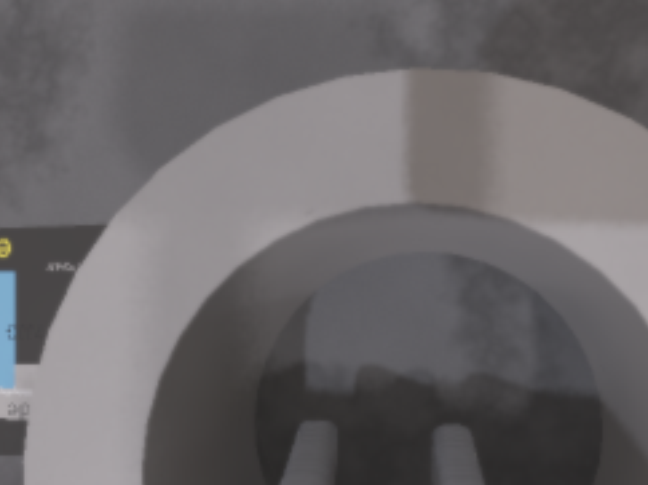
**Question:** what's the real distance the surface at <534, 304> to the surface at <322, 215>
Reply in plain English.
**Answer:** The segment joining the surface at <534, 304> and the surface at <322, 215> has a length of 0.061 meters.

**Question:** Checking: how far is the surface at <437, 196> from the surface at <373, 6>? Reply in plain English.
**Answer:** From the surface at <437, 196> to the surface at <373, 6> it is 0.074 meters.

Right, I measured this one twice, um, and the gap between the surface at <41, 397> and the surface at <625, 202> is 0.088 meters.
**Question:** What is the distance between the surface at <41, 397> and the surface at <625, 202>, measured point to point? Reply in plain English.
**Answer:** Straight-line distance, the surface at <41, 397> to the surface at <625, 202>: 0.088 meters.

